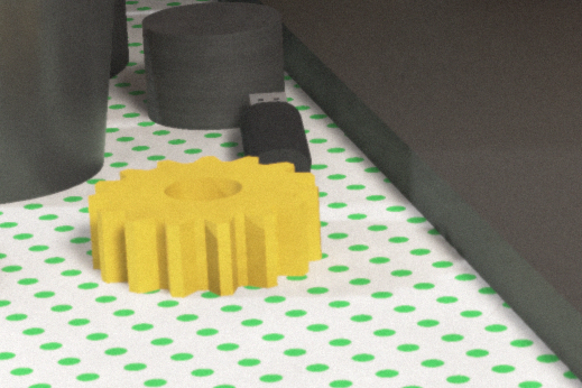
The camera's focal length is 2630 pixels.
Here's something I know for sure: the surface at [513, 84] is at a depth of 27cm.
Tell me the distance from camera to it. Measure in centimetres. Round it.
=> 27cm.
